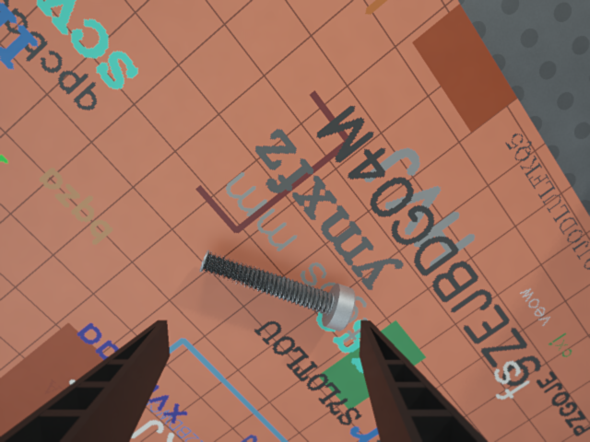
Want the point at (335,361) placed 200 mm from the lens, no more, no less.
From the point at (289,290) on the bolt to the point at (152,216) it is 78 mm.
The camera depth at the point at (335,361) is 223 mm.
